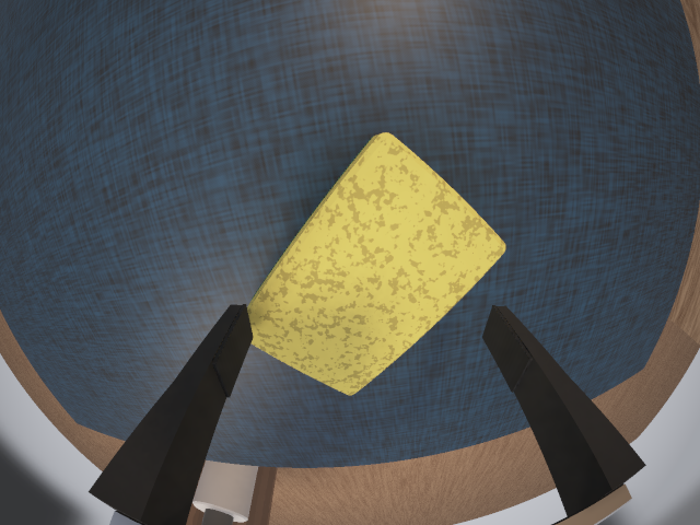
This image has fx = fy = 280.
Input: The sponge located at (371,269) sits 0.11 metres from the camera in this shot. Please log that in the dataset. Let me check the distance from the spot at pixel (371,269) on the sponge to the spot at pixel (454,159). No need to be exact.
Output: 0.07 metres
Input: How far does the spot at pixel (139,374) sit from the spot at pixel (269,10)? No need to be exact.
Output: 0.28 metres
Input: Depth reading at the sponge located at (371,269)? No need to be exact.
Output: 0.11 metres
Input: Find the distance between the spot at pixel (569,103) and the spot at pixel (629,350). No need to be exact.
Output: 0.29 metres
